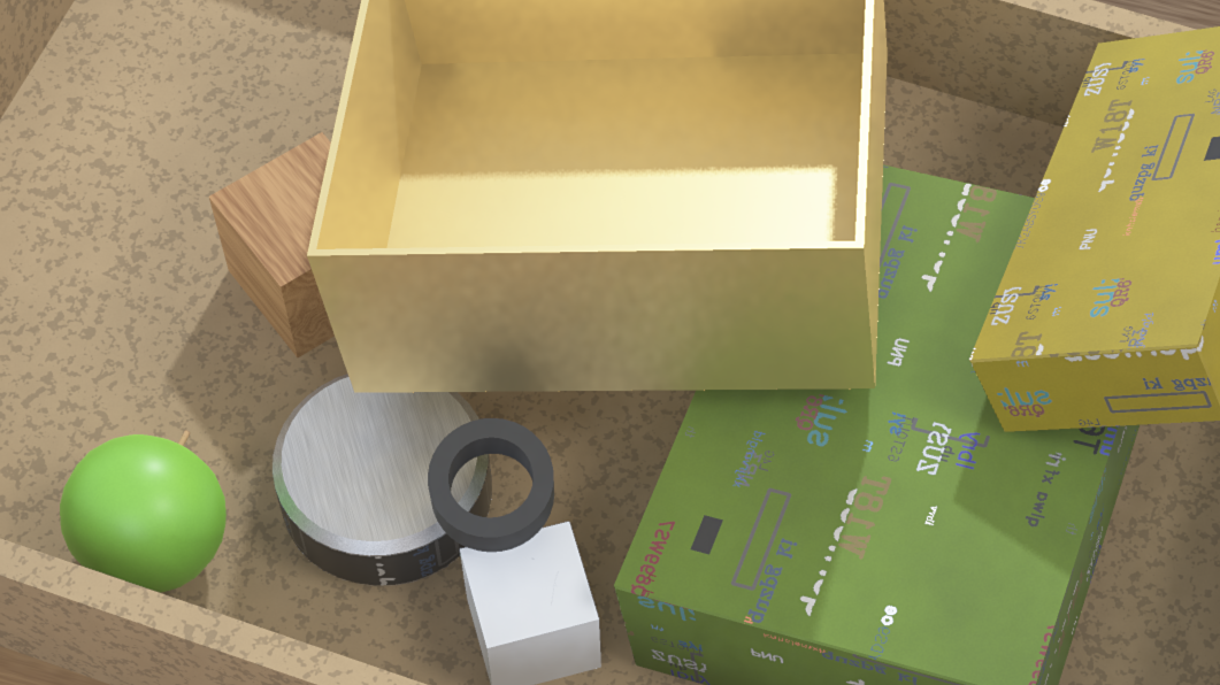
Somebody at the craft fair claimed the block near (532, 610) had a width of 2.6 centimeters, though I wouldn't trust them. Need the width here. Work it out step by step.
Depth ≈ 95.9 cm
Endpoints: (474, 622), (590, 592)
Size in the image = sqrt((590 - 474)^2 + (622 - 592)^2) = 120 px
Focal length ≈ 2550 px
True size = depth * size in the image / focal length = 95.9 * 120 / 2550 = 4.5 cm
